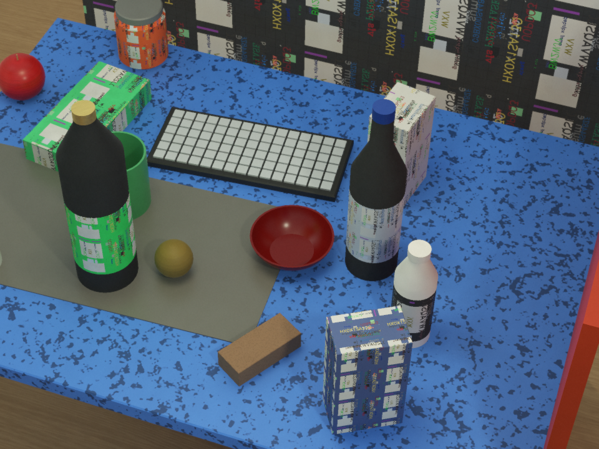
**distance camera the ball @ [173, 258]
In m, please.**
1.75 m

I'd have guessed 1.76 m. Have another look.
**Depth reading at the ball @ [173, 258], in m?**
1.75 m

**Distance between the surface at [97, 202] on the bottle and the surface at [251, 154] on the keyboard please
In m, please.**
0.37 m

